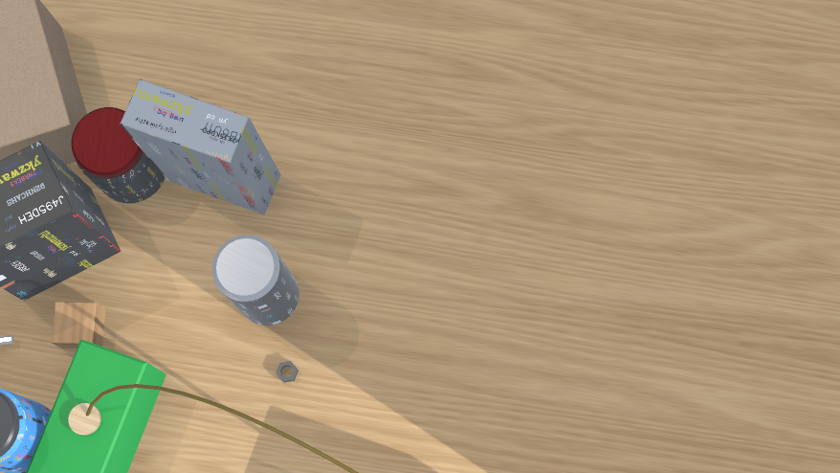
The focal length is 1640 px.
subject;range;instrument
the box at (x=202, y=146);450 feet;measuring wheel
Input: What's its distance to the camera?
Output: That 450 feet doesn't fit this picture. I'd estimate 4.1 feet.
